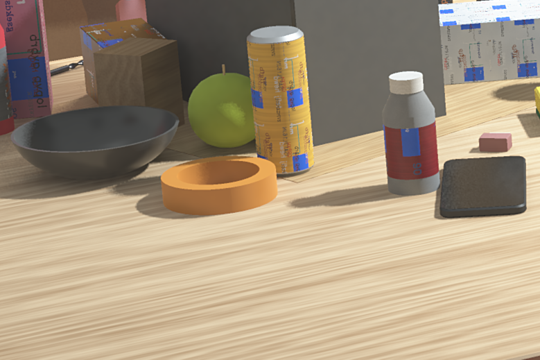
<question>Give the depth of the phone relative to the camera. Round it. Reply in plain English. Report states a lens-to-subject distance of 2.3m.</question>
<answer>The scene depth at the phone is 2.3m.</answer>
